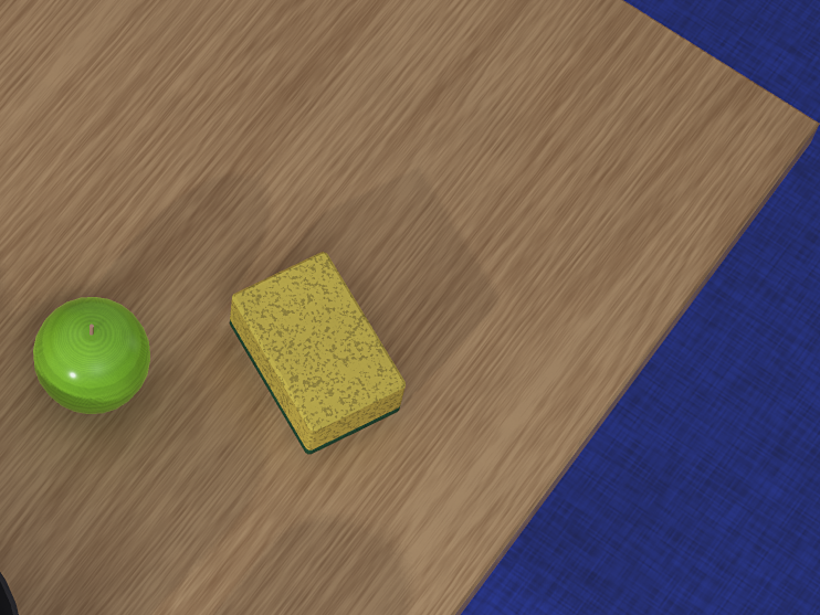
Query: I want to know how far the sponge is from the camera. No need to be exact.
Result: 1.7 m.
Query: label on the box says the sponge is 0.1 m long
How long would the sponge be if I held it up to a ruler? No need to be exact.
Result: According to the information above, 0.1 m.
